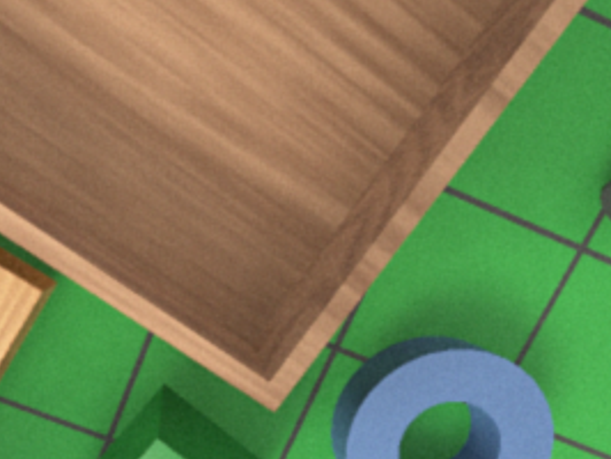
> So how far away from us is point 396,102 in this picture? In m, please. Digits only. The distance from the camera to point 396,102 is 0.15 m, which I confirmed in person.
0.15
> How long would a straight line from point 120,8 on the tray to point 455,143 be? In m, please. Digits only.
0.08
